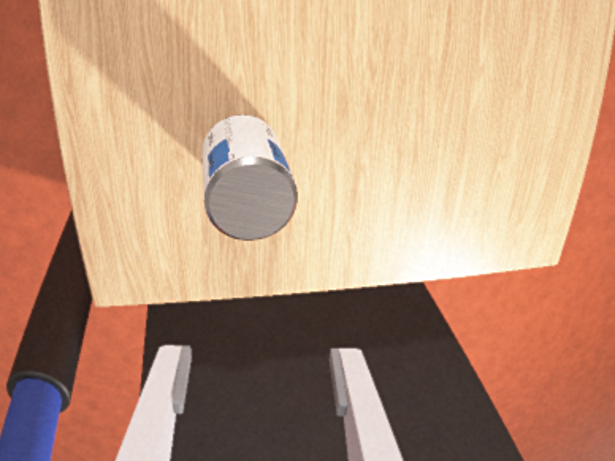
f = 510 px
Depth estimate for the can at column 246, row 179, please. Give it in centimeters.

38.2 centimeters

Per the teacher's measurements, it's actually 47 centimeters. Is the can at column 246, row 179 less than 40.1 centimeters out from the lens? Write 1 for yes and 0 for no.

0

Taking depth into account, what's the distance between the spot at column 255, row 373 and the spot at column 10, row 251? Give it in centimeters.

122.8 centimeters

